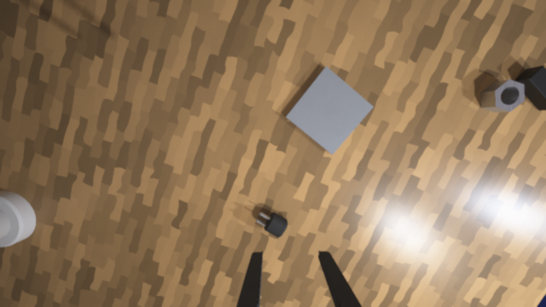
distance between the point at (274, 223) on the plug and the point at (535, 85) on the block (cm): 41
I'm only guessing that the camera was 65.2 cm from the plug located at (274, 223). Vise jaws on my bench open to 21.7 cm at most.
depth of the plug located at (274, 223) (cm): 30.3
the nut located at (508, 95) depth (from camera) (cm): 28.6
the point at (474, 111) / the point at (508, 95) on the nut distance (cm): 4.3
